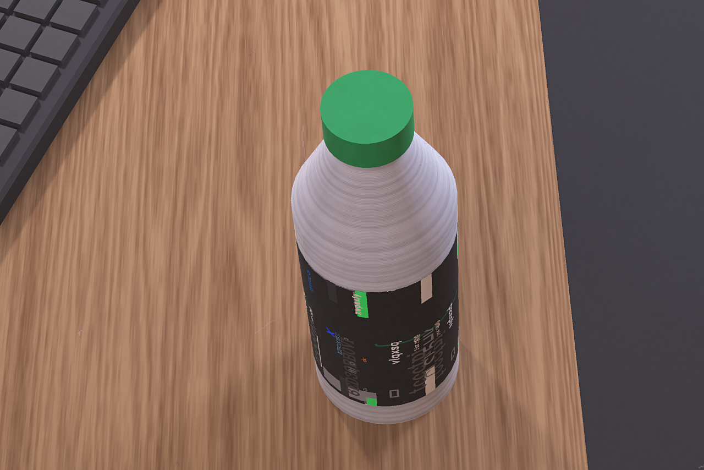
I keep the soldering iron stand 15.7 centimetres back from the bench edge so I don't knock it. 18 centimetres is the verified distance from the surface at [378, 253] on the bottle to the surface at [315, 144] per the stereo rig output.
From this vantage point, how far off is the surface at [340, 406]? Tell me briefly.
Depth: 64.9 centimetres.

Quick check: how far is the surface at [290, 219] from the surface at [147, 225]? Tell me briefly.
Straight line: 6 centimetres.

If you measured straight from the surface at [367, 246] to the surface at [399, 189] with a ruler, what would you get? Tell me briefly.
I get 2.3 centimetres.

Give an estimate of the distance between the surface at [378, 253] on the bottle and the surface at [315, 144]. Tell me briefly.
18 centimetres, as you mentioned.

